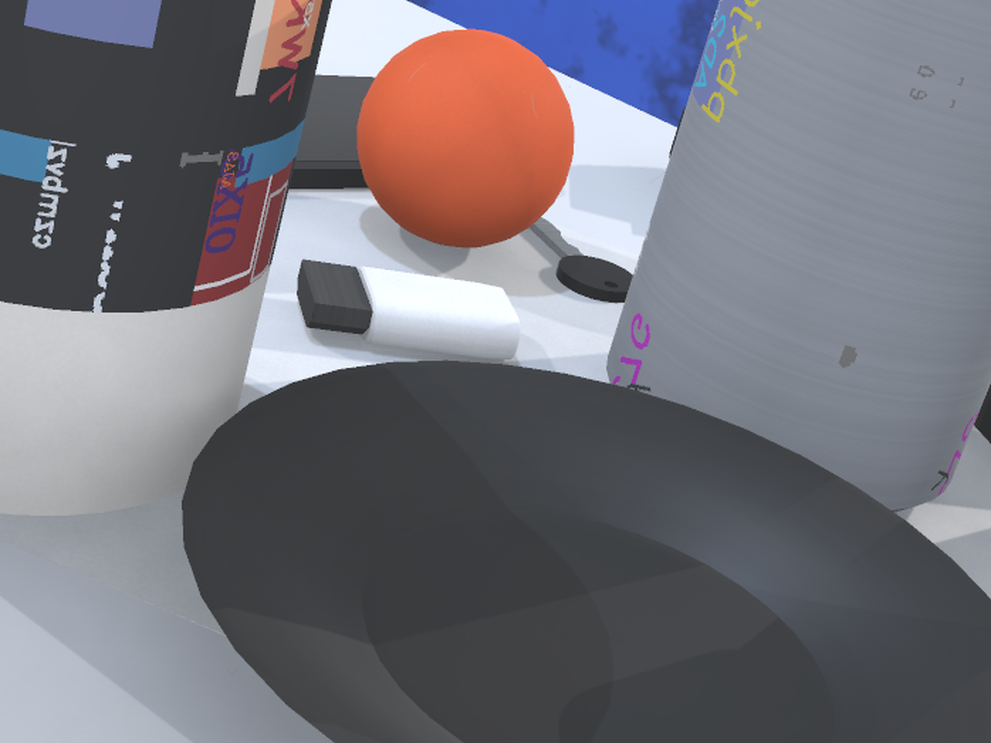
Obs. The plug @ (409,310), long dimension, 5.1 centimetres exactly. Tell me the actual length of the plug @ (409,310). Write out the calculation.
Actual size = 5.1 cm (given)
So the length is 5.1 cm.
